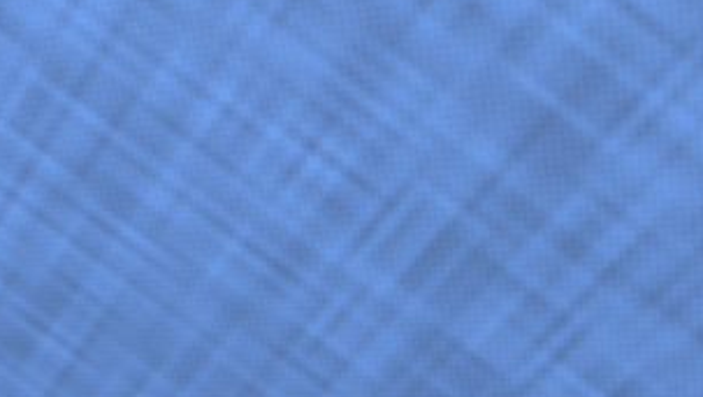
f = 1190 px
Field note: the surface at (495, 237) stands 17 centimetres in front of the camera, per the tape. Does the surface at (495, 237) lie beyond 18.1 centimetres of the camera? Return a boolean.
false

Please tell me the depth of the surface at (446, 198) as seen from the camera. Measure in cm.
16.9 centimetres

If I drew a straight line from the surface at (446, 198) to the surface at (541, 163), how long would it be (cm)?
1.4 centimetres

